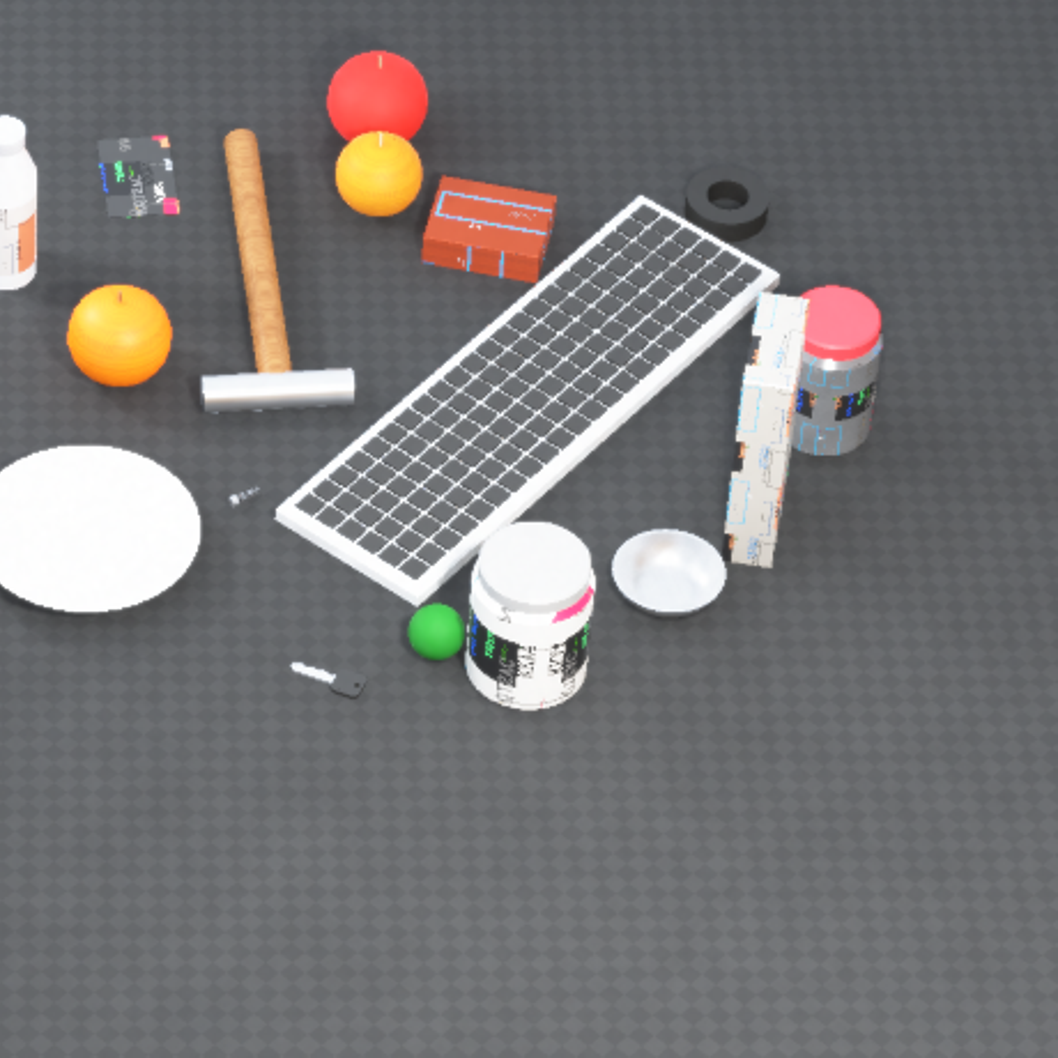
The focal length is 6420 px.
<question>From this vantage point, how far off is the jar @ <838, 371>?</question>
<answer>Around 15.1 feet</answer>
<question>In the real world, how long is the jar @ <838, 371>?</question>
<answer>Around 0.4 feet</answer>
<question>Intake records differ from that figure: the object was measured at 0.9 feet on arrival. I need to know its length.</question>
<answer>0.9 feet</answer>
